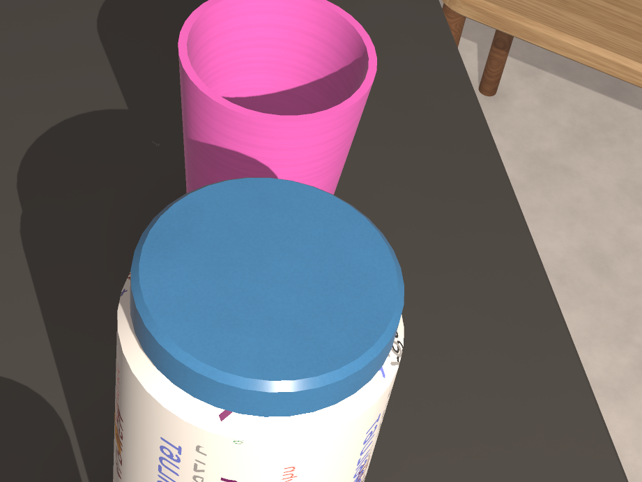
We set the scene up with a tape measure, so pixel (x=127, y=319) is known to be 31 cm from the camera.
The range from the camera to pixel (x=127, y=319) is 31 cm.
